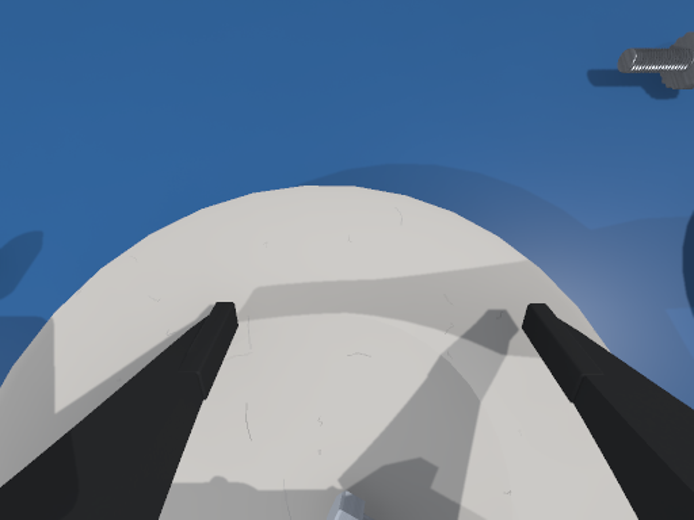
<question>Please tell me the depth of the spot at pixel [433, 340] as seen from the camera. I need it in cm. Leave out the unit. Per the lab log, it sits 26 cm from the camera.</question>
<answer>26</answer>
